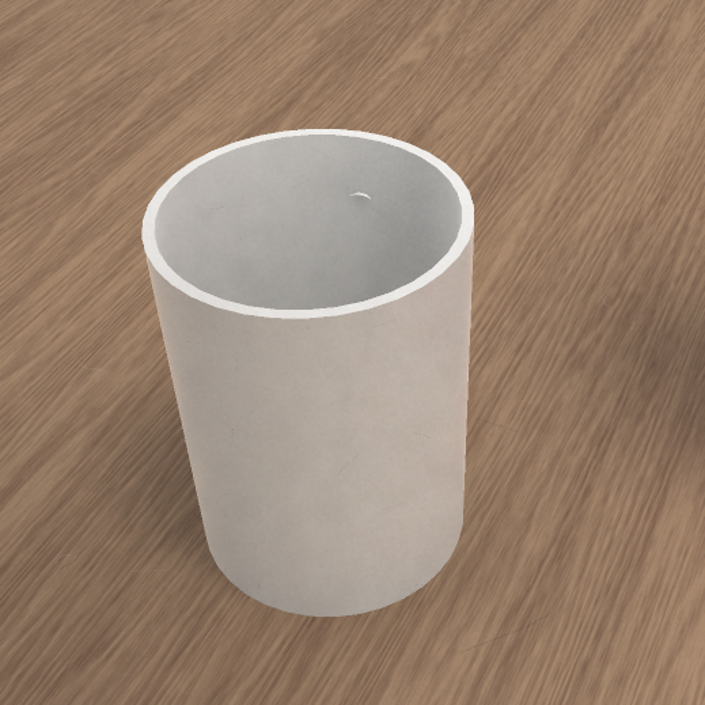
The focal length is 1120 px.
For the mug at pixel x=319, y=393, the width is 76mm.
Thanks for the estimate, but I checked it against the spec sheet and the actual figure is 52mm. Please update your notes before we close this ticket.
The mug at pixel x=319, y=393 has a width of 52mm.
